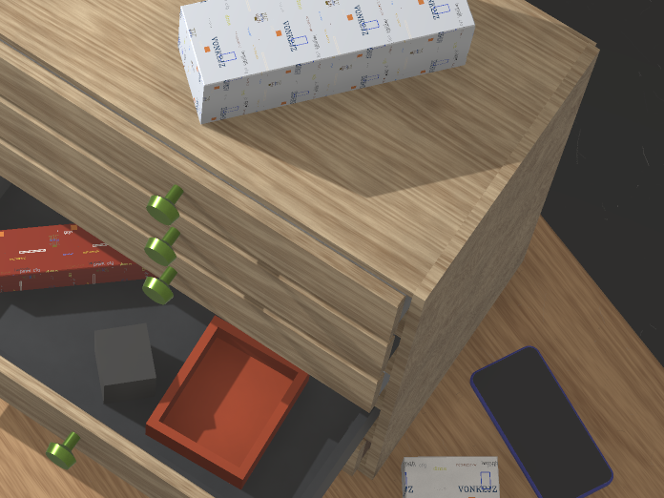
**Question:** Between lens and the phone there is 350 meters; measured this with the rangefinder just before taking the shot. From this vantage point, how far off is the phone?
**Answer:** It looks closer to 2.64 meters, so I'd double-check that 350 meters.

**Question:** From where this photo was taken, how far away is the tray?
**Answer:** It's 2.55 meters away.

